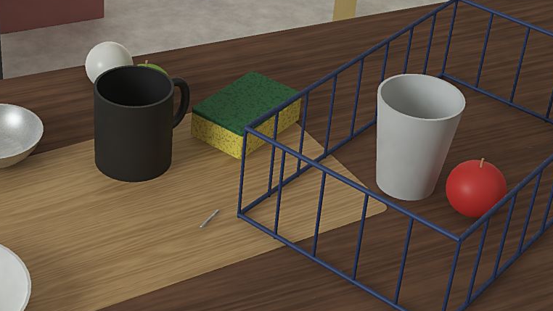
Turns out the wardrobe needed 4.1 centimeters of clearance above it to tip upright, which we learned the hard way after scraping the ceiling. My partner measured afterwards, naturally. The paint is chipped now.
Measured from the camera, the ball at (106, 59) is 125.3 centimeters away.
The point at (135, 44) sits 310.5 centimeters from the camera.
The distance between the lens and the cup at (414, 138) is 110.3 centimeters.
